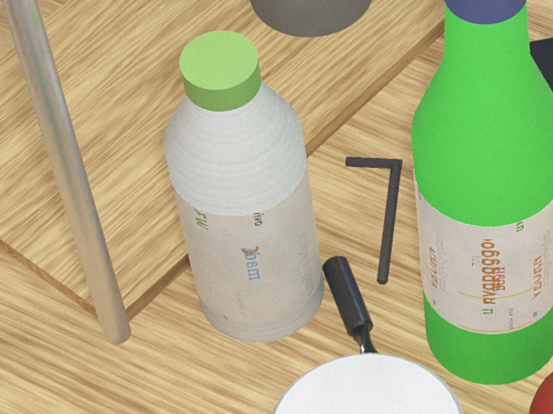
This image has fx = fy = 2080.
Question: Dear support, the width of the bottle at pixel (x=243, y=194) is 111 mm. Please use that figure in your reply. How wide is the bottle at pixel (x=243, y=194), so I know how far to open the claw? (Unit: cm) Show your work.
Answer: Physical span = 11.1 cm (your figure)
There's nothing to calculate: the width is 11.1 cm.
